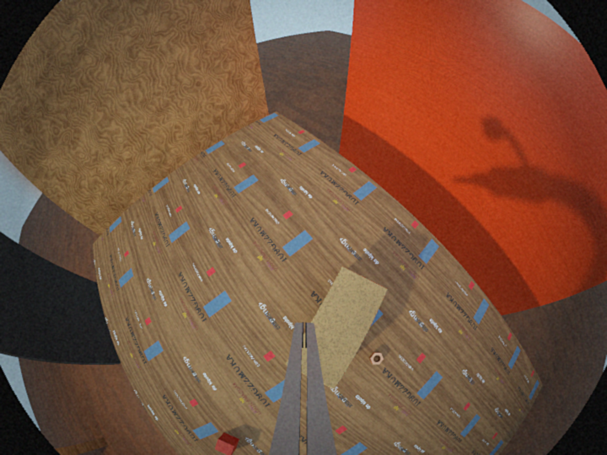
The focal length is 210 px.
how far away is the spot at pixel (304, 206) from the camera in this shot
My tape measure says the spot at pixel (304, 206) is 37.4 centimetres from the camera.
37.4 centimetres
